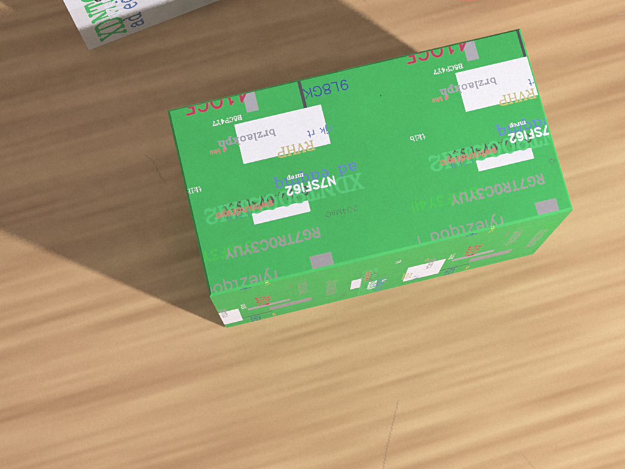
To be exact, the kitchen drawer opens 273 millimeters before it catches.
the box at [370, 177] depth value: 406 millimeters
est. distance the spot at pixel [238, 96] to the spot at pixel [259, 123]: 11 millimeters
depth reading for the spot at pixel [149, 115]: 491 millimeters
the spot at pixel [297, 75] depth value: 495 millimeters
